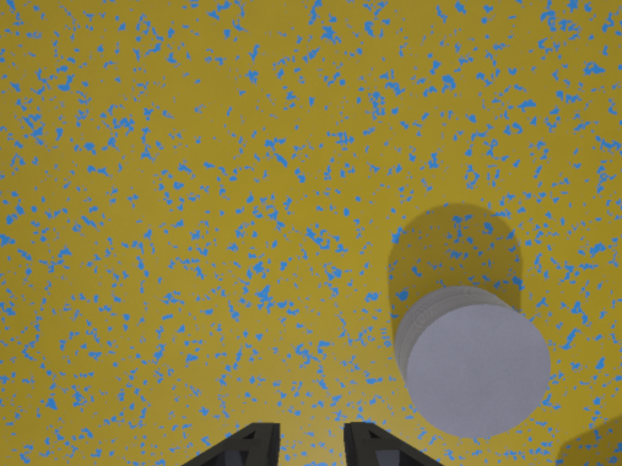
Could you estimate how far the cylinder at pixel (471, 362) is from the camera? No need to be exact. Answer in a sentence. I'd estimate 0.15 meters.
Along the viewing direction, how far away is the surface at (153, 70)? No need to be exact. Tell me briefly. About 0.15 meters from the camera.
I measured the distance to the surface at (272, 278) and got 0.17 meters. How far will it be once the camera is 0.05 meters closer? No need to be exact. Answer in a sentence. It works out to 0.12 meters.
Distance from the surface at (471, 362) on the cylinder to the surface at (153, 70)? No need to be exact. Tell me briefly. 0.16 meters
